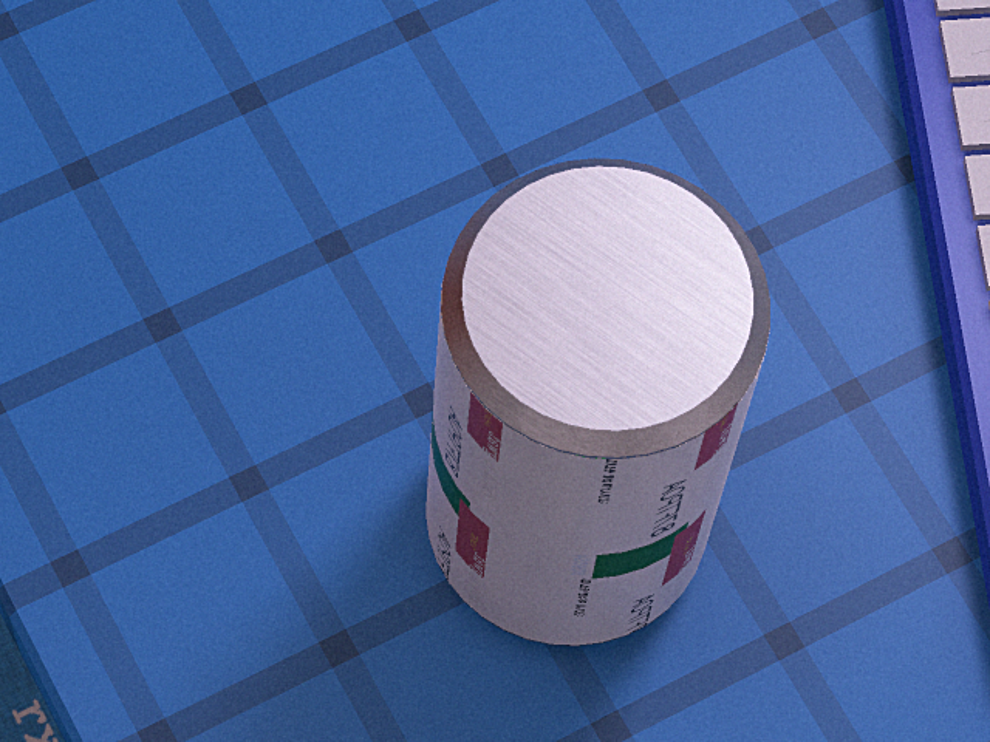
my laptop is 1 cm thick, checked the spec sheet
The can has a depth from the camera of 60 cm.
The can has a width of 6 cm.
